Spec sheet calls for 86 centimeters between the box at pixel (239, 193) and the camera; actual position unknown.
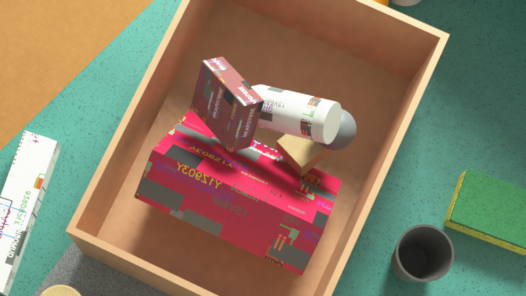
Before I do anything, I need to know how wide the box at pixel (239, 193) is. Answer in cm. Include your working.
Distance from the camera ≈ 114.6 cm
Edge pixels: (153, 149), (324, 229)
Size in the image = sqrt((324 - 153)^2 + (229 - 149)^2) = 189 px
Focal length ≈ 1010 px
Physical size = distance from the camera * size in the image / focal length = 114.6 * 189 / 1010 = 21.4 cm
